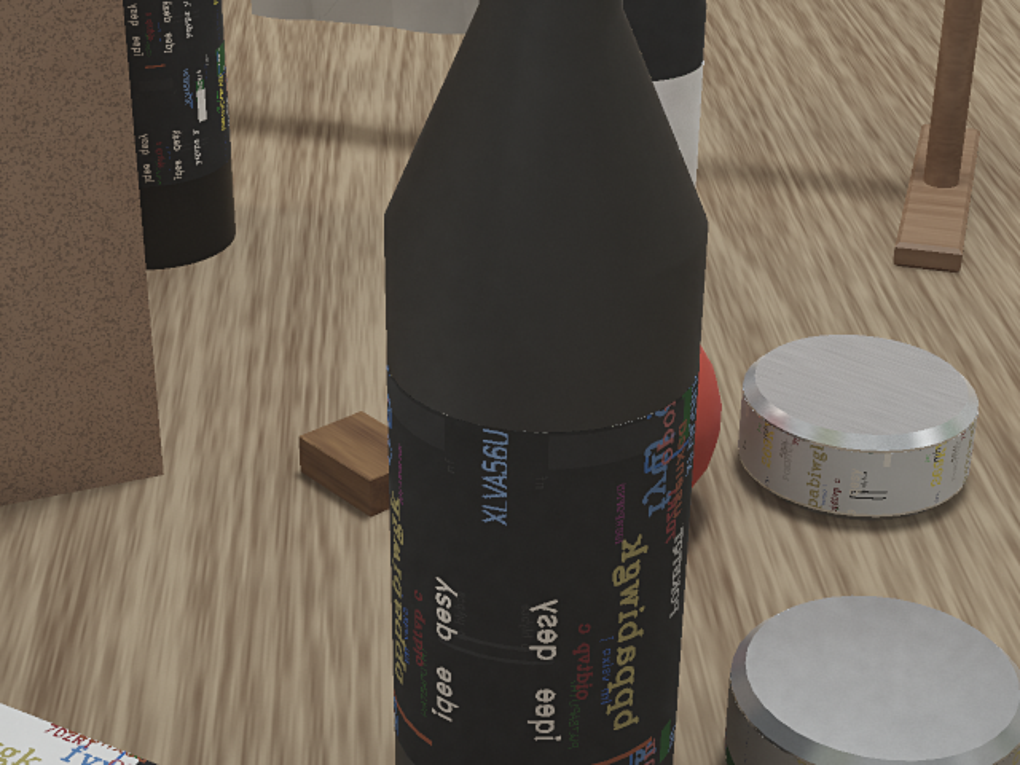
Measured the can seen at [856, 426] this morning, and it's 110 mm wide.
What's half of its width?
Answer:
55 mm
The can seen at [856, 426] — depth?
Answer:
around 890 mm
